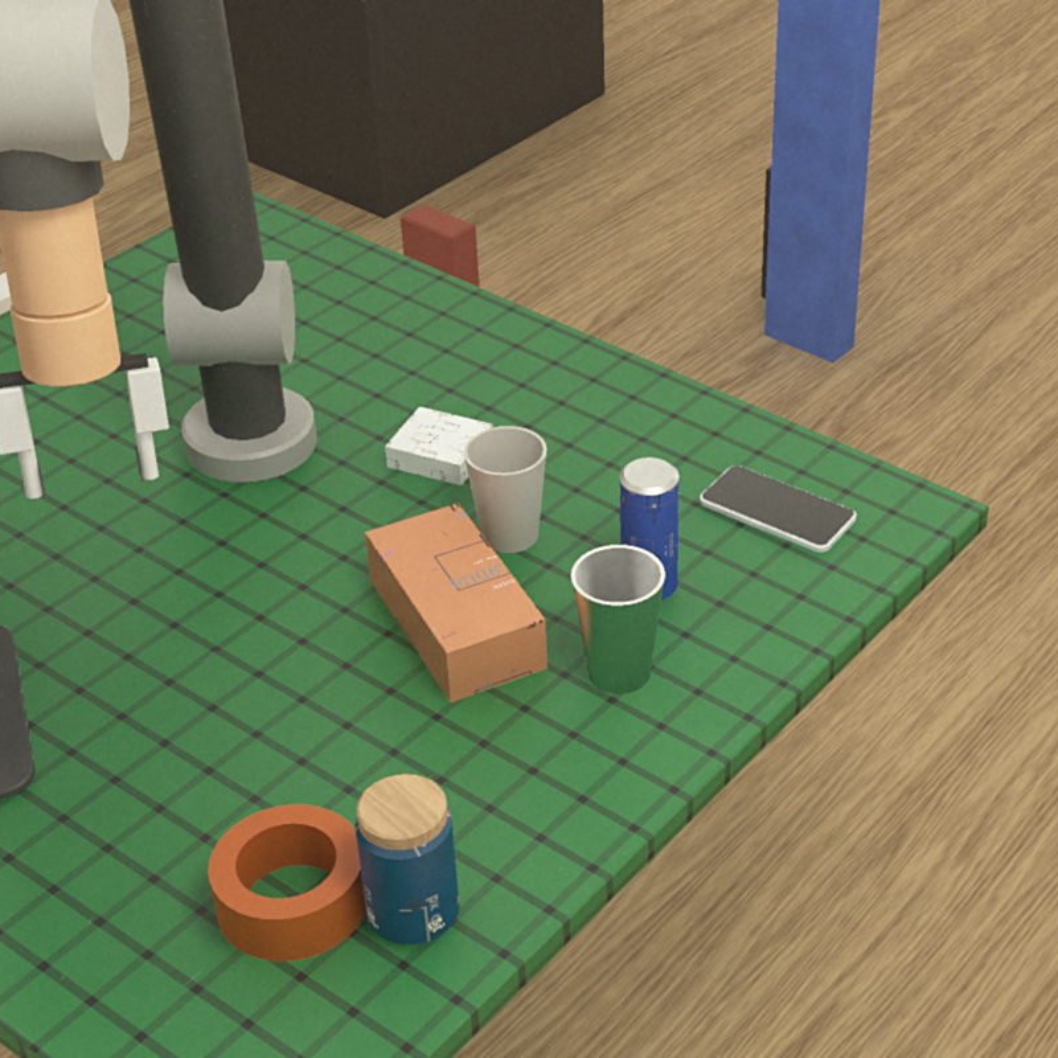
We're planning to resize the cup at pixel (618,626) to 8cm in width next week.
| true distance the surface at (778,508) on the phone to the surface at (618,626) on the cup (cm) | 31 |
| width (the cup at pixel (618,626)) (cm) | 7 |
